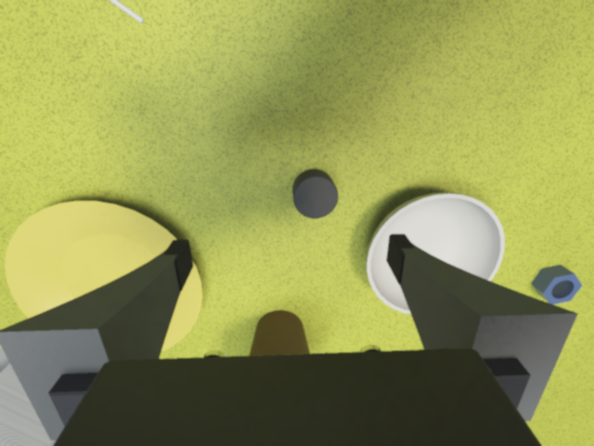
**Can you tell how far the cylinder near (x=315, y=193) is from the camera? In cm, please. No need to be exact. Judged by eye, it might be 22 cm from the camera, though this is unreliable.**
25 cm

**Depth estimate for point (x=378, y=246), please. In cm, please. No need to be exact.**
29 cm

